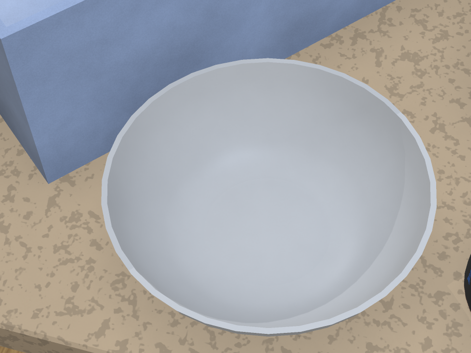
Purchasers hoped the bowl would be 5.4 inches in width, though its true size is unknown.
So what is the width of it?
~6.7 inches
